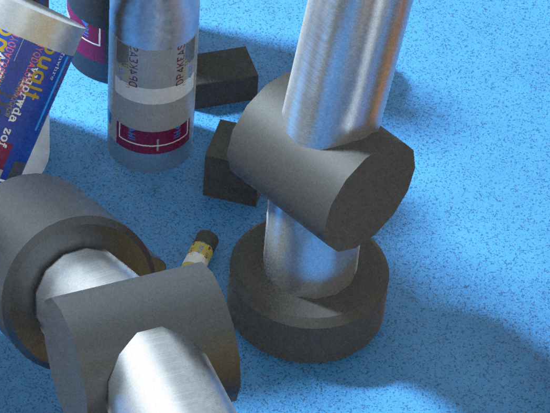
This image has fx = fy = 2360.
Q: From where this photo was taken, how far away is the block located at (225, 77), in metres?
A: 1.38 m, roughly.
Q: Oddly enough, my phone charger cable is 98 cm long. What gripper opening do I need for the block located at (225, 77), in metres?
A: Somewhere near 0.04 m.
